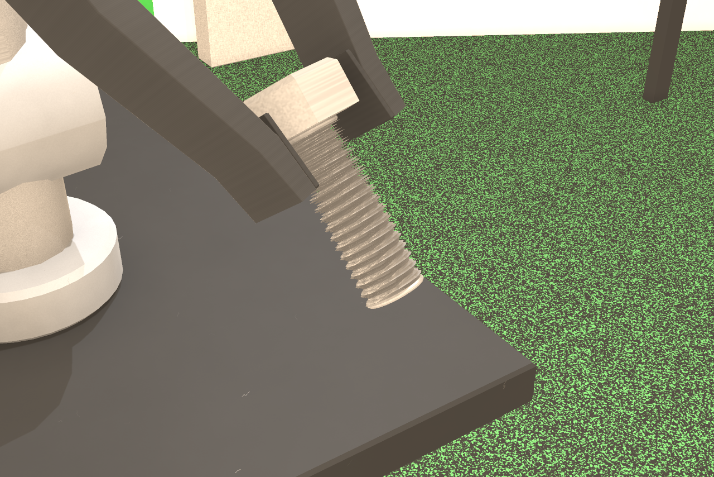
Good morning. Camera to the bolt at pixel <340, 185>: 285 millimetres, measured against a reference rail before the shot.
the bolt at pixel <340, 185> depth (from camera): 285 millimetres
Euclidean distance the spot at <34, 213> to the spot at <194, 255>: 132 millimetres
